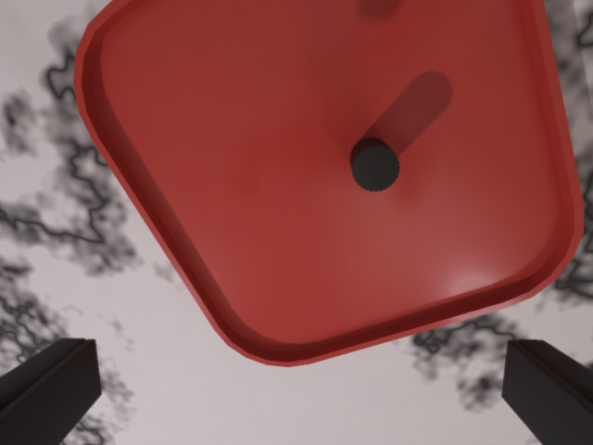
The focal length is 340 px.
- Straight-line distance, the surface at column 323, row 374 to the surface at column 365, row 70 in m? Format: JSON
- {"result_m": 0.161}
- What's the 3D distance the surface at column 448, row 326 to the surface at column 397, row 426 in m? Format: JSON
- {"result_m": 0.078}
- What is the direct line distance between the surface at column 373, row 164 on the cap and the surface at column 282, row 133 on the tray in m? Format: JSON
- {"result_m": 0.044}
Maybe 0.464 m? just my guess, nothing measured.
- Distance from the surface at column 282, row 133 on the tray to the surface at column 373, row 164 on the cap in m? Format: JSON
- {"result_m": 0.044}
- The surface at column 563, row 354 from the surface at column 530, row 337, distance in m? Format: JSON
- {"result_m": 0.114}
